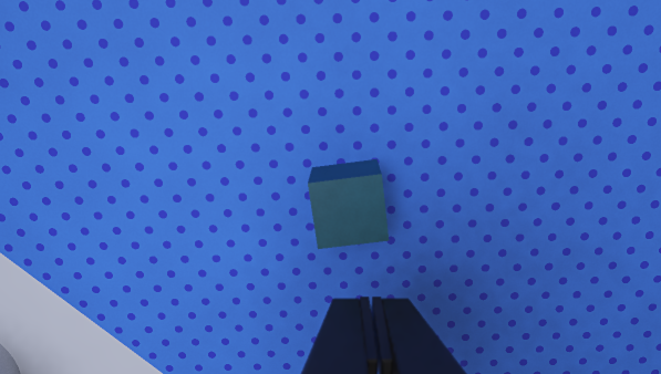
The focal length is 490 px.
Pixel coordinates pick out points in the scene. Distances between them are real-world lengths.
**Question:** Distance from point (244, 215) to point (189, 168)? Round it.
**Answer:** 3 cm

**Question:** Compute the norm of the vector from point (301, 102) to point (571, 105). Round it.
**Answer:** 10 cm

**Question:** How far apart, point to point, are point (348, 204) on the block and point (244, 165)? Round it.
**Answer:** 5 cm

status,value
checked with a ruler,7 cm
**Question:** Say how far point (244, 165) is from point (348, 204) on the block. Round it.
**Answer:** 7 cm

